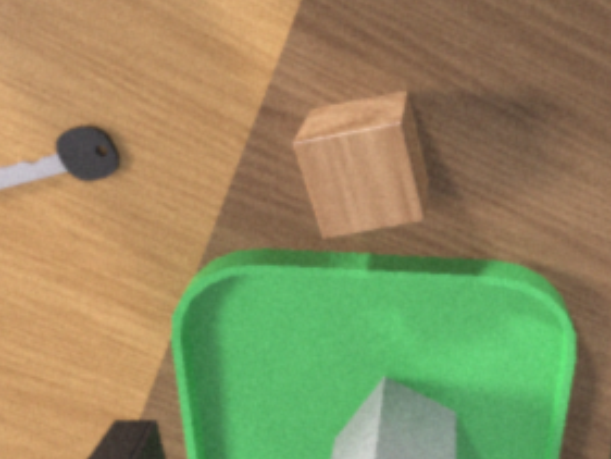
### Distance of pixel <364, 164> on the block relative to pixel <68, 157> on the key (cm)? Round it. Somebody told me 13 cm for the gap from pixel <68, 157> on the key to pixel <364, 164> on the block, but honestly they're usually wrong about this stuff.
Somewhere around 10 cm.

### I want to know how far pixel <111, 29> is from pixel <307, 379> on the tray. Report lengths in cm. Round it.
Close to 14 cm.

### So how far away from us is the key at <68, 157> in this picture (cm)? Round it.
That's 25 cm.

